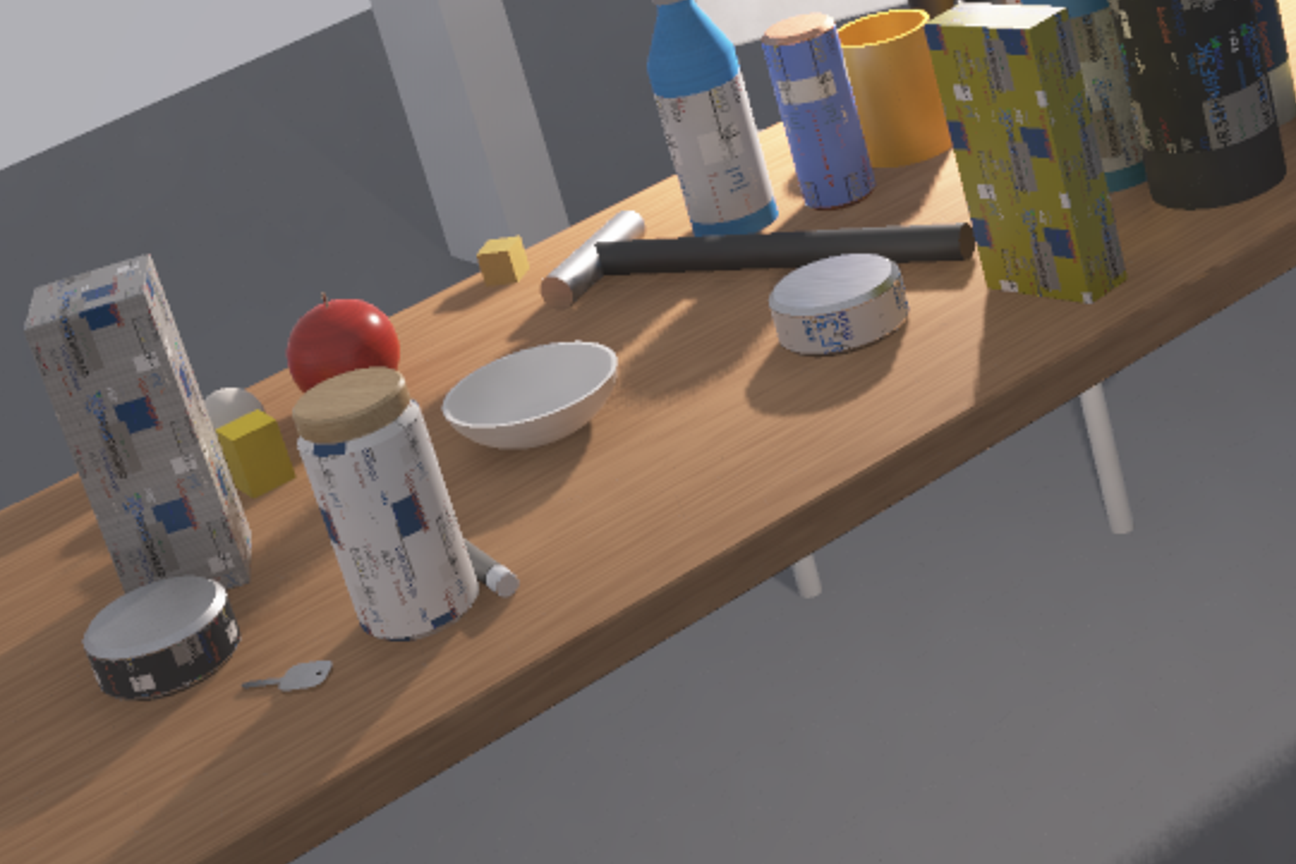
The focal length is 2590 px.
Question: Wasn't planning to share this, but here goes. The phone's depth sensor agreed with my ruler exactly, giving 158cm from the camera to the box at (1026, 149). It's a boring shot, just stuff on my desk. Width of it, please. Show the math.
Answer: Distance ≈ 158.0 cm (given)
Edges: (960, 168), (1095, 138)
Apparent size = √((1095 − 960)² + (168 − 138)²) = 138 px
Physical size = distance × apparent size ÷ focal length = 158.0 × 138 ÷ 2590 = 8.4 cm
